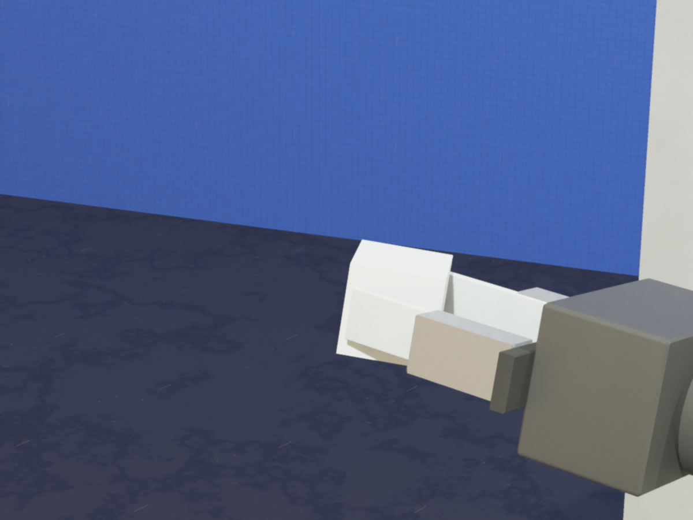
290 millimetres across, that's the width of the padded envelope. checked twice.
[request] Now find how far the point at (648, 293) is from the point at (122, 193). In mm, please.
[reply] ~3024 millimetres.
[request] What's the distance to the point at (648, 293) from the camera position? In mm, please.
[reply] ~699 millimetres.
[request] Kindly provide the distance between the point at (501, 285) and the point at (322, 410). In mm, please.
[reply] ~559 millimetres.
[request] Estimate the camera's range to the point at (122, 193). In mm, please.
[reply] ~3676 millimetres.
